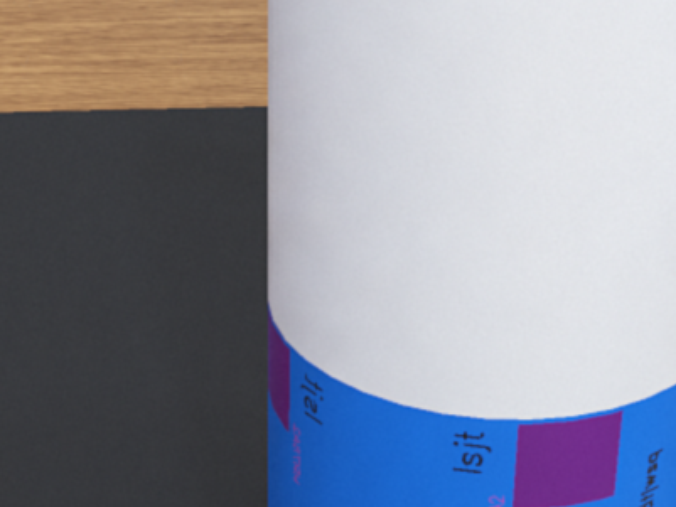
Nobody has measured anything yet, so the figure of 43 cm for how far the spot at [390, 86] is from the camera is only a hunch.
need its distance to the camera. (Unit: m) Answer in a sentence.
Seen from the camera, the spot at [390, 86] lies at a depth of 0.342 meters.
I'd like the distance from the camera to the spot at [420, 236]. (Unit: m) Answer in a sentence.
The spot at [420, 236] has a depth from the camera of 0.352 meters.
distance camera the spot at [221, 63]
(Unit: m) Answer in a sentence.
Along the camera's viewing axis, the spot at [221, 63] is 2.797 meters out.
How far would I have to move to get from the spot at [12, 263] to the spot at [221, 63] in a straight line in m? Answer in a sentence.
The vector from the spot at [12, 263] to the spot at [221, 63] has a length of 2.082 meters.
